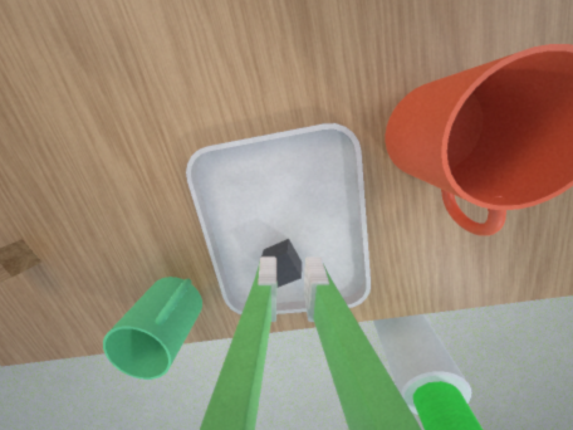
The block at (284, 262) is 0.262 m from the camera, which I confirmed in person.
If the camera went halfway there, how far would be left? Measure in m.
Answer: 0.131 m
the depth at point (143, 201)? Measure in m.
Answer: 0.289 m
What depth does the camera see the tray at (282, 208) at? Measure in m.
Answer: 0.278 m
